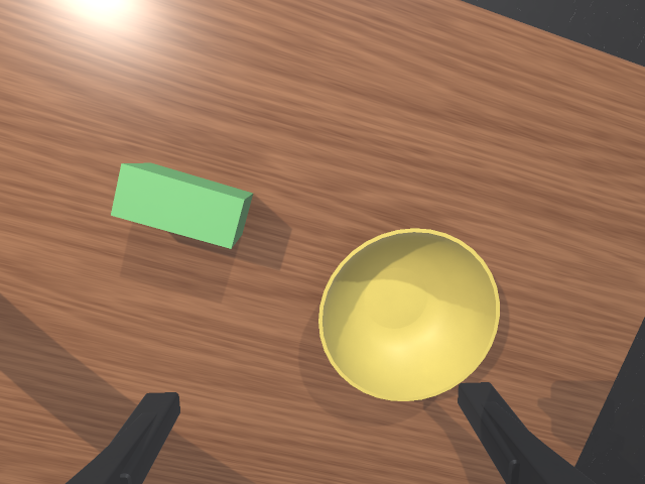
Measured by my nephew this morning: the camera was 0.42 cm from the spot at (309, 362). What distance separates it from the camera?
About 38.1 cm, going by the photo. Is 0.42 cm a typo?
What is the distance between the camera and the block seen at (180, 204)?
about 28.7 cm
